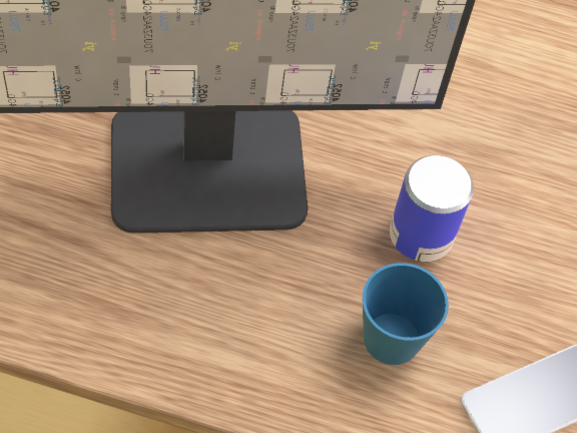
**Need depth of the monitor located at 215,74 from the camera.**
About 46.9 inches

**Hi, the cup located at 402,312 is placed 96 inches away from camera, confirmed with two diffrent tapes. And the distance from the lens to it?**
96 inches

